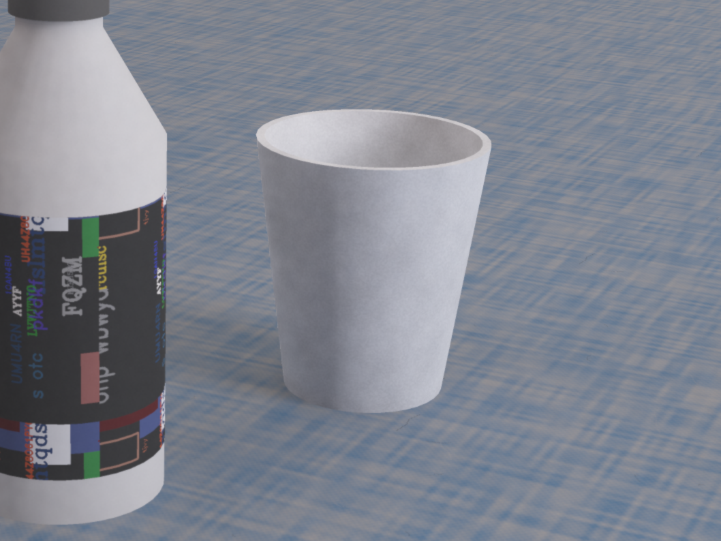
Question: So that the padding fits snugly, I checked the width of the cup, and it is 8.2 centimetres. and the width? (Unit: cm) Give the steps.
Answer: True size ≈ 8.2 cm (from the question)
There's nothing to calculate: the width is 8.2 cm.
